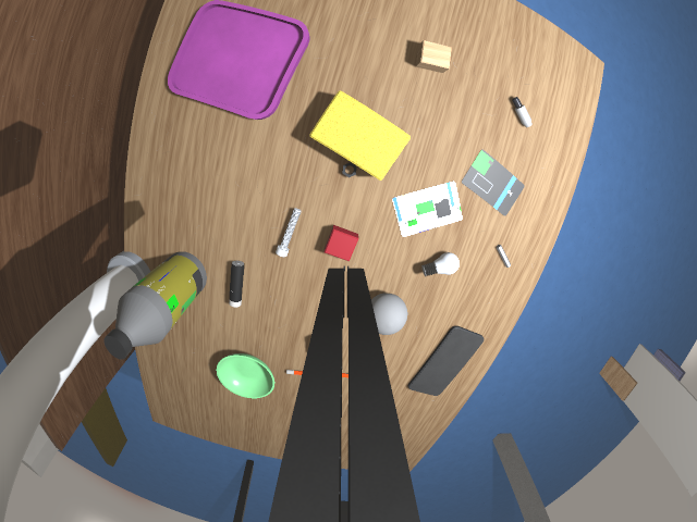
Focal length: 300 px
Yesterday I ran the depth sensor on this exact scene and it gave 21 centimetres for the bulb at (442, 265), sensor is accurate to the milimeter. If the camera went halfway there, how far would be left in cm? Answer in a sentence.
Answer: That would be 10.5 cm.
